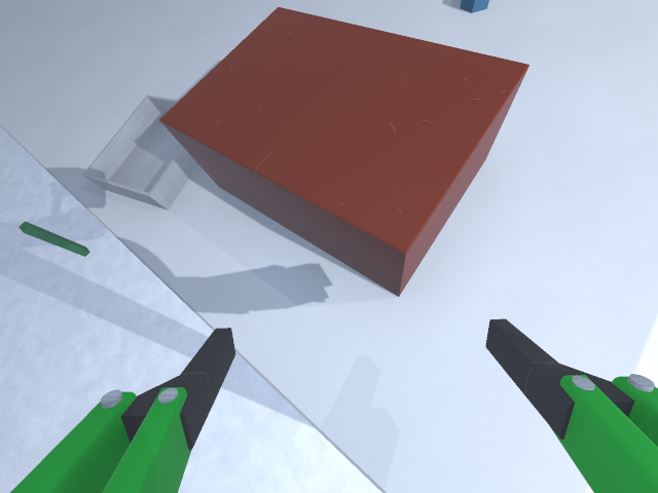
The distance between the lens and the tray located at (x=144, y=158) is 28.4 cm.
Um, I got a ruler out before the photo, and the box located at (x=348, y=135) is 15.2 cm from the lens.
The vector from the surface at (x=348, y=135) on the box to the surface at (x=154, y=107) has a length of 25.8 cm.
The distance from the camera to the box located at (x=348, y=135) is 15.2 cm.
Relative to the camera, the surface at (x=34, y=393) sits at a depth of 118.2 cm.
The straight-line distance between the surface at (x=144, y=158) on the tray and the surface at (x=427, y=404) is 31.9 cm.
